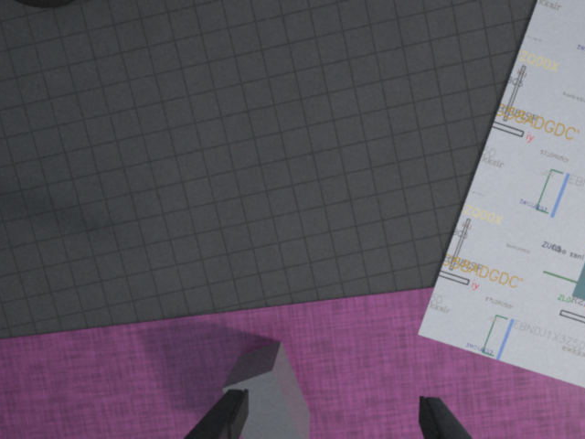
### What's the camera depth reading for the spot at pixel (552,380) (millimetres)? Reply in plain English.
The camera sees the spot at pixel (552,380) at a depth of 266 mm.

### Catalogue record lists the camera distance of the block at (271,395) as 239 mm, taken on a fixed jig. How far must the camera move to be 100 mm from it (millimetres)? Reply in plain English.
That would be 139 mm.

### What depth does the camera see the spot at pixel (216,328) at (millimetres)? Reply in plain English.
Seen from the camera, the spot at pixel (216,328) lies at a depth of 283 mm.

